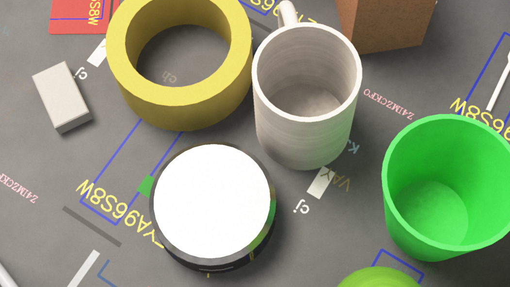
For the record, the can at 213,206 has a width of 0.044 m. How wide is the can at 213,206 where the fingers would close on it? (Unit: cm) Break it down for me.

True span ≈ 4.4 cm (your figure)
No estimate is needed, so the answer is 4.4 cm.
